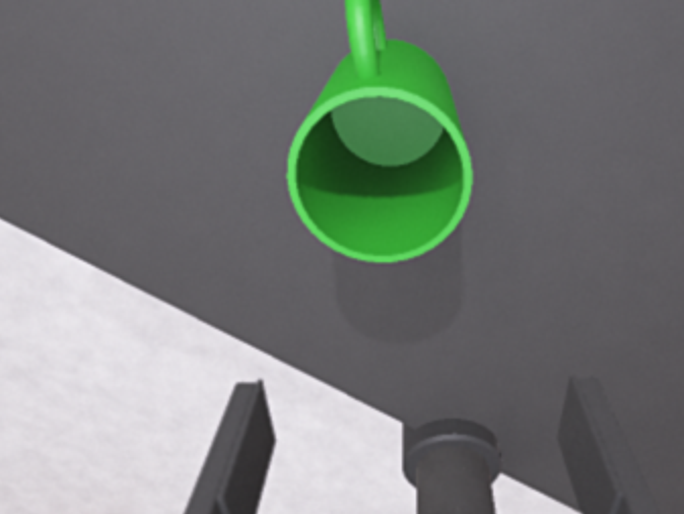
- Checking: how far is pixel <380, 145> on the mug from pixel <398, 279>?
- 0.099 m.
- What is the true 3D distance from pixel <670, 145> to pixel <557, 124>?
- 0.071 m.
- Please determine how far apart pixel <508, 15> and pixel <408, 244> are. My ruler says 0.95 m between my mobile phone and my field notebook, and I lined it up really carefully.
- 0.143 m.
